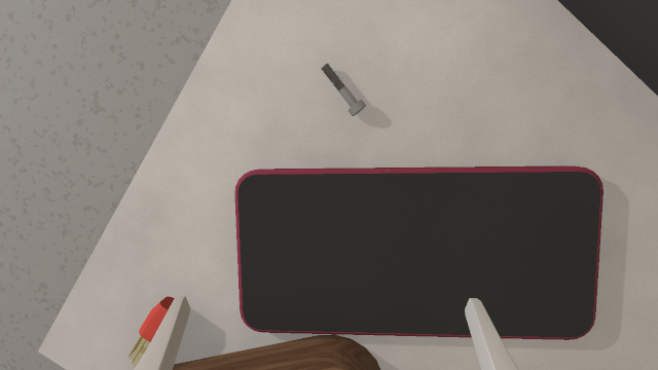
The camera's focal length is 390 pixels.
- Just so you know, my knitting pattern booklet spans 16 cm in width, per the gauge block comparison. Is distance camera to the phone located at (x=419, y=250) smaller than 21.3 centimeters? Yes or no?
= yes
